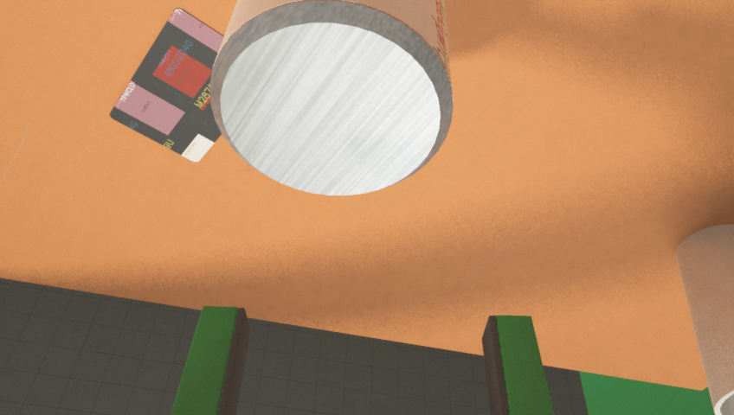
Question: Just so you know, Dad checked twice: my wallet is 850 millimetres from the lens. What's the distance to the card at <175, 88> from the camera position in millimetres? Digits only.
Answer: 307

